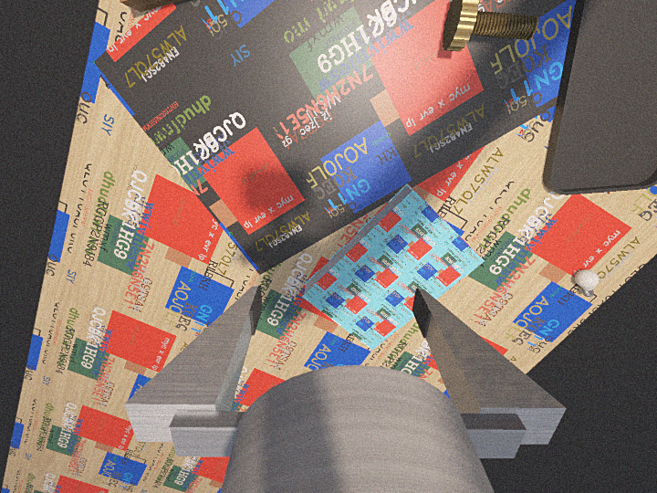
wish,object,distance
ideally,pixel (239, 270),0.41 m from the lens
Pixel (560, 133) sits 0.35 m from the camera.
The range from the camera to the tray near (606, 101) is 0.35 m.
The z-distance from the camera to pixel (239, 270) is 0.45 m.
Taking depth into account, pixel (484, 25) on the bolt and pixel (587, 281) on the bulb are 0.34 m apart.
